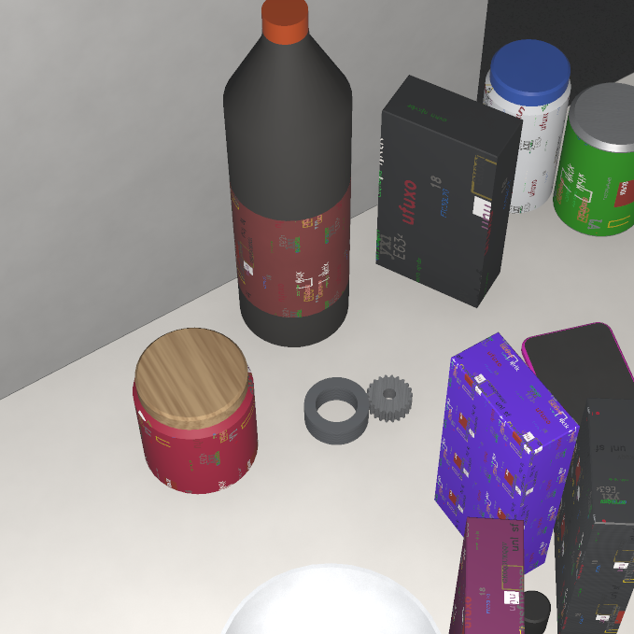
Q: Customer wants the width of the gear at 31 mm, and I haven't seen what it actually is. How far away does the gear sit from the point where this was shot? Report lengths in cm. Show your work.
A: Actual size ≈ 3.4 cm
Opposite edges: (368, 402), (412, 394)
Size in the image = √((412 - 368)² + (402 - 394)²) = 45 px
Focal length ≈ 1520 px
Depth = focal length · actual size / size in the image = 1520 · 3.4 / 45 = 114.8 cm
